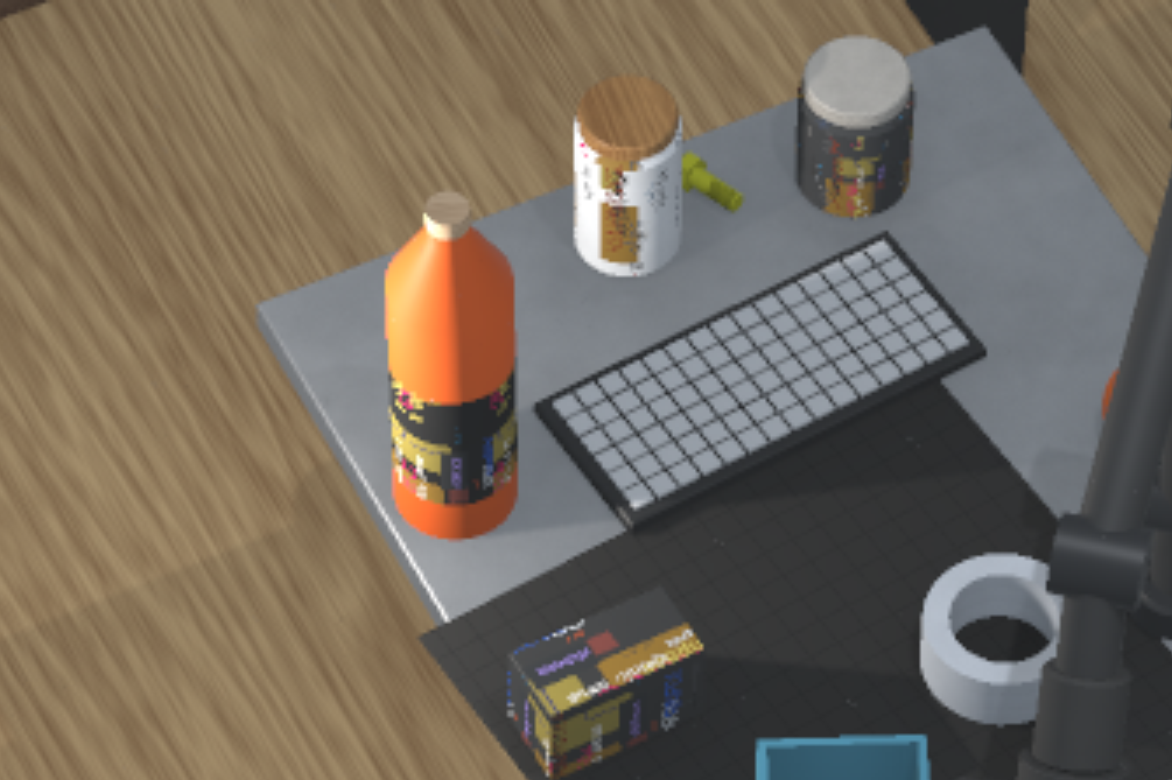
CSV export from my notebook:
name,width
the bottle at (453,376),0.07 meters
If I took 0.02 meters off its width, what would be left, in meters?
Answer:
0.05
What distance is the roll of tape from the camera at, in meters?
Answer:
3.9
